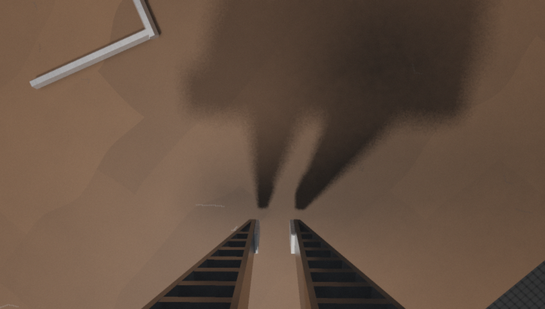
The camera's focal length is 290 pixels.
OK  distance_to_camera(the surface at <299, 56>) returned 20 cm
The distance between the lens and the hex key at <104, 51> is 19.8 cm.
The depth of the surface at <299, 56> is 20 cm.
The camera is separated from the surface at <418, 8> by 19.2 cm.
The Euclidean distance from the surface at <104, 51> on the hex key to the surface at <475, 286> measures 32.3 cm.
